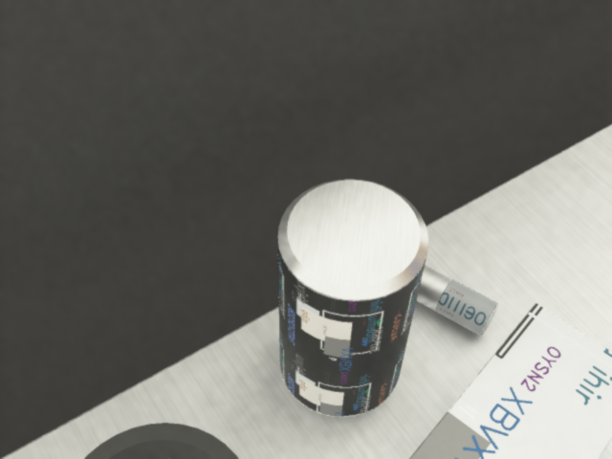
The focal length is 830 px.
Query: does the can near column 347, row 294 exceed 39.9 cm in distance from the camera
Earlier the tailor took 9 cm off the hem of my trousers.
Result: no
